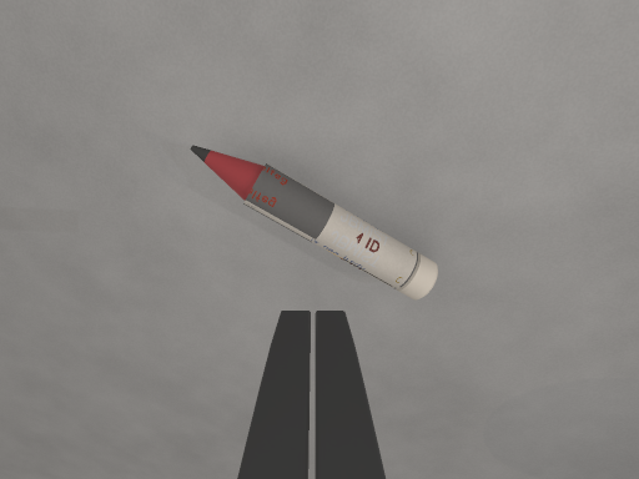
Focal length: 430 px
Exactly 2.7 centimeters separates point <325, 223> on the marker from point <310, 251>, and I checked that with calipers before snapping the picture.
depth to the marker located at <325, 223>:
13.6 centimeters
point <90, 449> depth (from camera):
27.6 centimeters
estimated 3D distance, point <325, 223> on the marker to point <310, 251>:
2.7 centimeters
